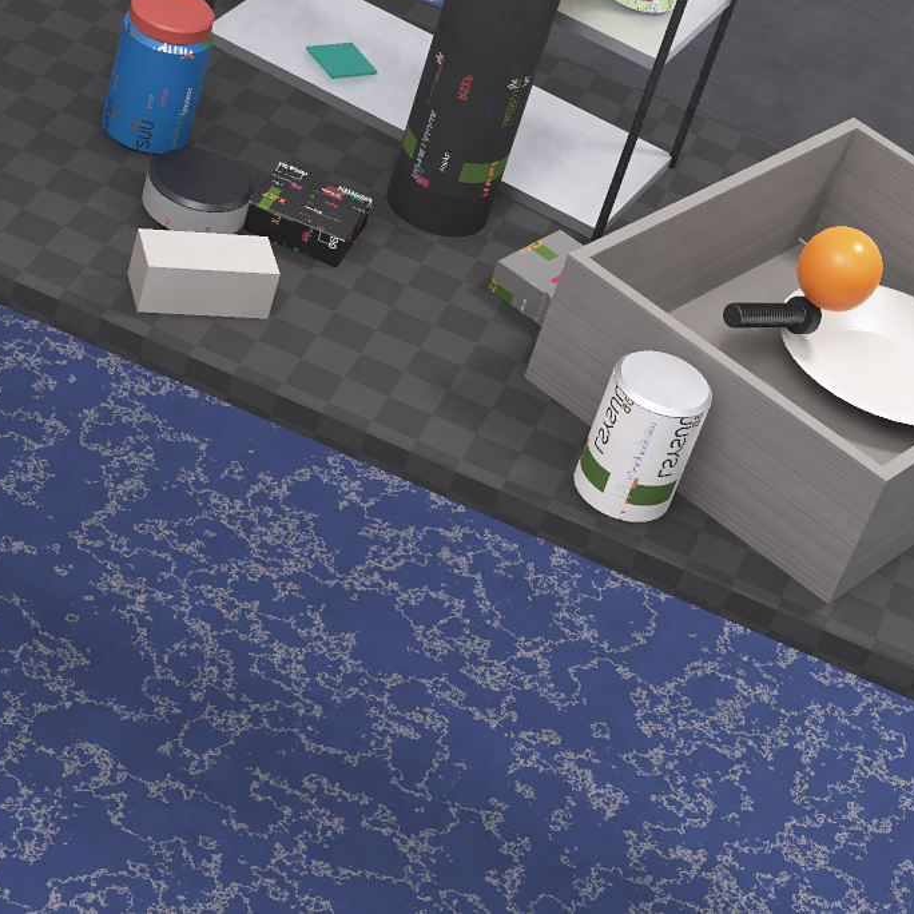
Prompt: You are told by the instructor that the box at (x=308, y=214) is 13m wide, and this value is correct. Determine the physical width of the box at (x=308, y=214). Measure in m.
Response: Roughly 0.1m. The 13m figure must have the wrong number or unit.

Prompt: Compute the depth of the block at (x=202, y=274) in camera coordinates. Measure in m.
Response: 2m

